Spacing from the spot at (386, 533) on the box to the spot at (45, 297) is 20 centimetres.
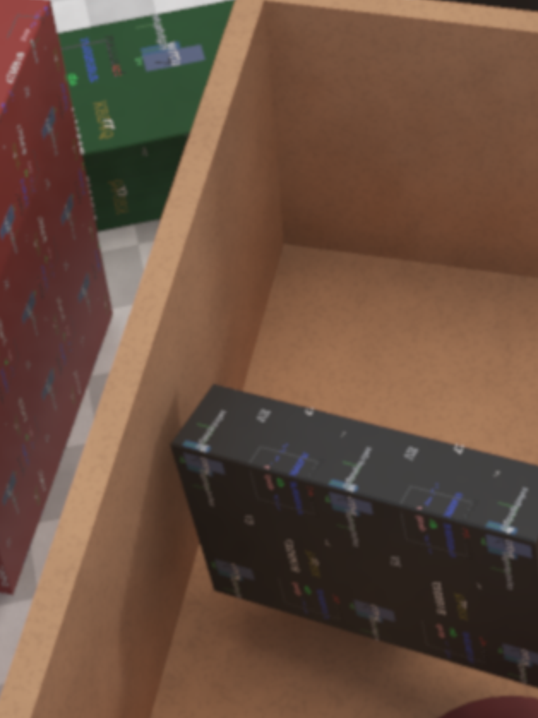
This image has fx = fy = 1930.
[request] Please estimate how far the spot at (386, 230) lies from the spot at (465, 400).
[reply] 9.5 centimetres
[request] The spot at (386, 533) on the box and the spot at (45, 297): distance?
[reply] 20 centimetres
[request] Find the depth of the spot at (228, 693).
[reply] 81.3 centimetres
